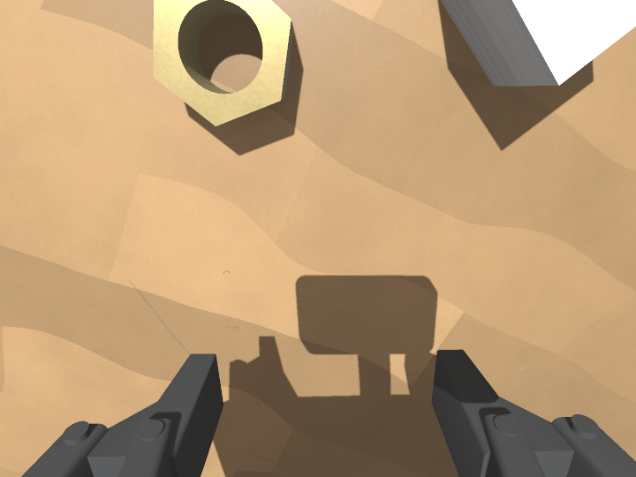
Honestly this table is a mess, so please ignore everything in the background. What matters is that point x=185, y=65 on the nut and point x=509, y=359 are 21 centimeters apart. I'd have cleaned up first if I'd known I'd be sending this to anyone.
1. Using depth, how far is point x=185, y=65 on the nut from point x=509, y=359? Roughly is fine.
21 centimeters
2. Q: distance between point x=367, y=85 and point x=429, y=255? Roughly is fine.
~8 centimeters
